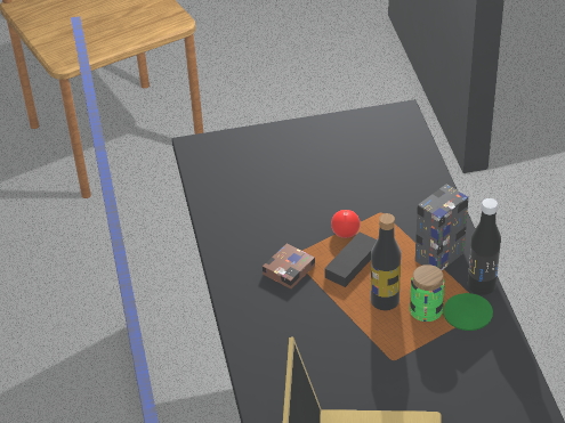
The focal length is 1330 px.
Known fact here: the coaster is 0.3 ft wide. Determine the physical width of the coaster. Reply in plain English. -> Using the given value, 0.3 ft.
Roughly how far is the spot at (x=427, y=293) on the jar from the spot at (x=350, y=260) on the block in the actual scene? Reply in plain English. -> I get 0.7 ft.
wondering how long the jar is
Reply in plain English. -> It's 0.3 ft long.
